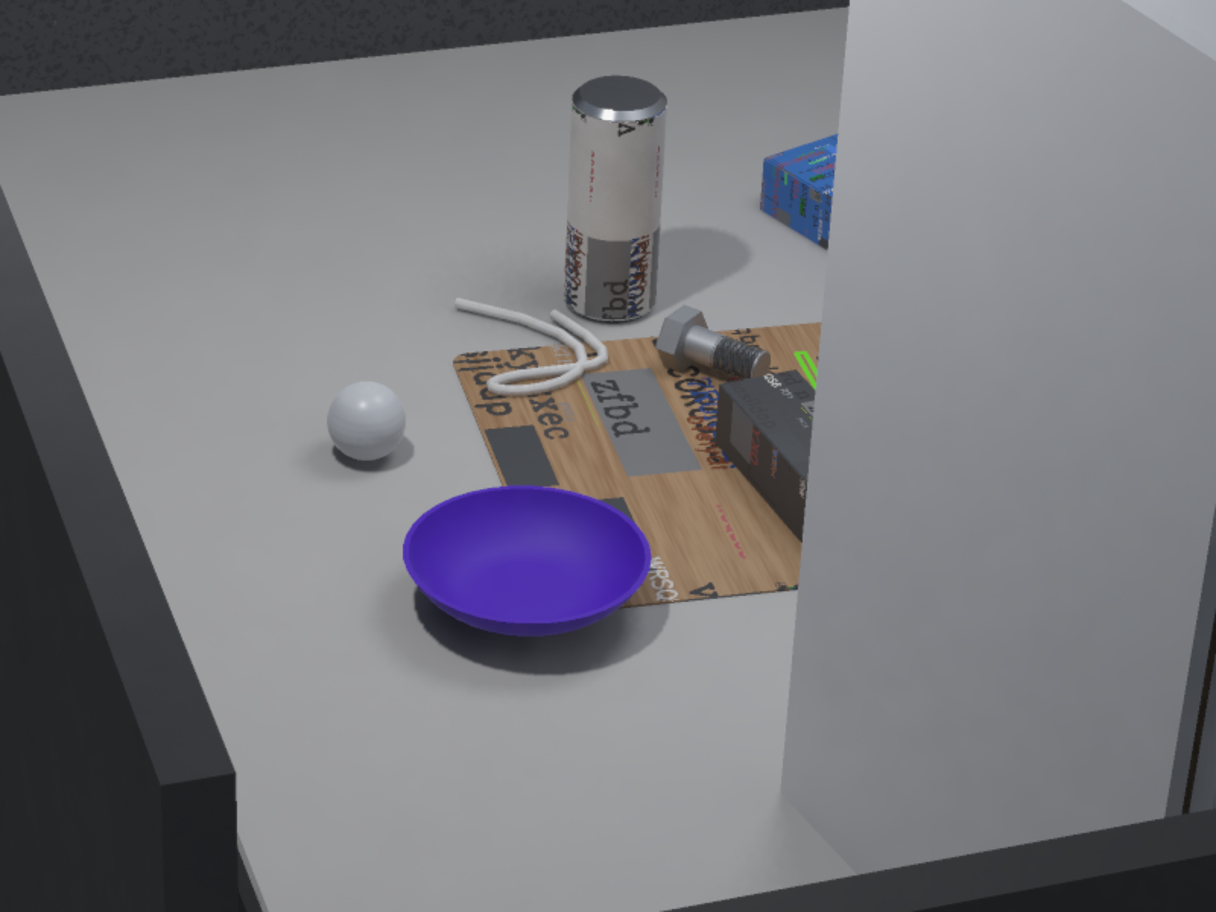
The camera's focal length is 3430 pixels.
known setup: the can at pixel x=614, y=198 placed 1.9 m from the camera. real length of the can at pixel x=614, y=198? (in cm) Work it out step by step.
Distance ≈ 190.0 cm (your figure)
Opposite edges: (606, 323), (621, 77)
Span in pixels = √((621 - 606)² + (323 - 77)²) = 246 px
Physical span = distance × span in pixels / focal length = 190.0 × 246 / 3430 = 13.6 cm
